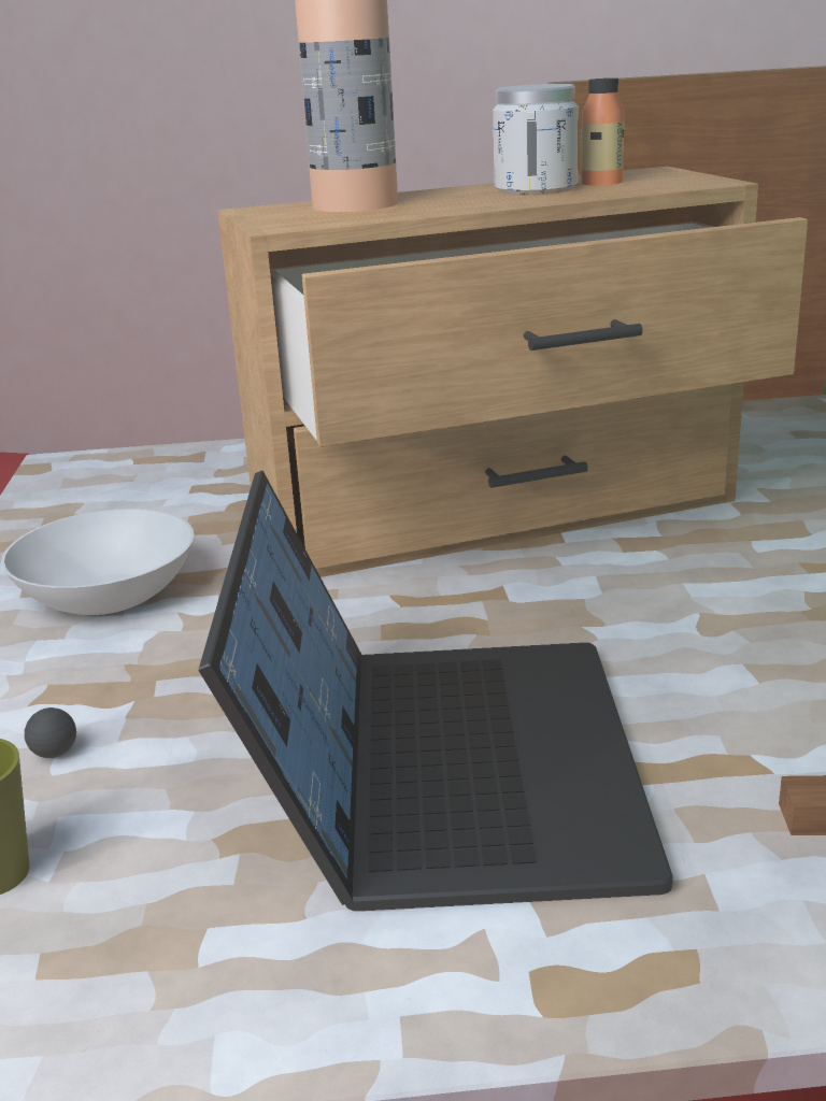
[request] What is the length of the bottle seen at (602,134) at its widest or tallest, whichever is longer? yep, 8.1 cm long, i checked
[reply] 8.1 cm
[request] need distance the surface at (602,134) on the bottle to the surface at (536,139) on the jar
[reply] roughly 7.1 cm
